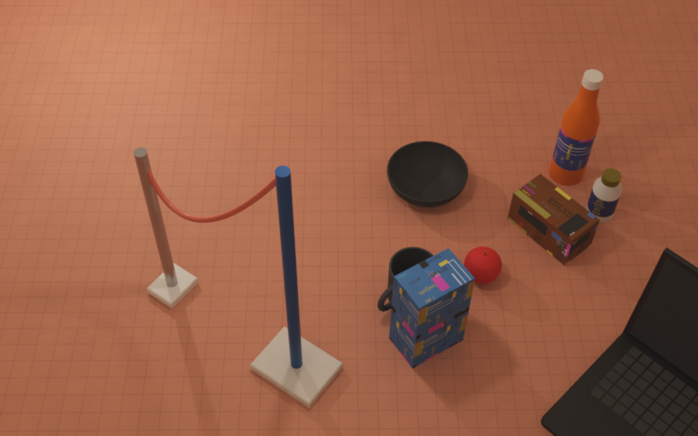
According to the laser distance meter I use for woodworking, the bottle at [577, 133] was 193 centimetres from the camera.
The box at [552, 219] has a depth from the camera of 189 centimetres.
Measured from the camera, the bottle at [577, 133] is 193 centimetres away.
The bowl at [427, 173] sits 207 centimetres from the camera.
